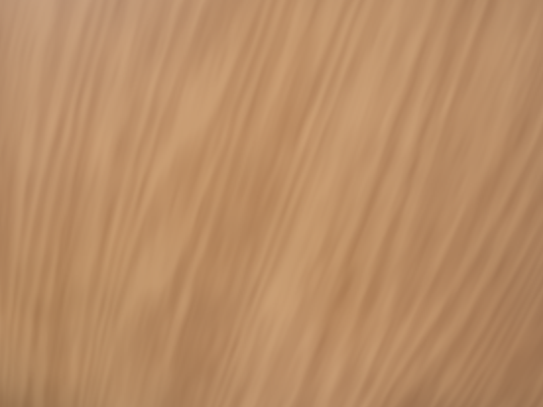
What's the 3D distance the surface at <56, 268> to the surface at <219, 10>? 5.3 cm
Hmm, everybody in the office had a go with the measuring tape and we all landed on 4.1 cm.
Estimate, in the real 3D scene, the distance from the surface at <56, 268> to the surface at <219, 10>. 4.1 cm
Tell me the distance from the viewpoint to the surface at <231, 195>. 7 cm
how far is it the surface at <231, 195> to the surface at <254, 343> 2.2 cm
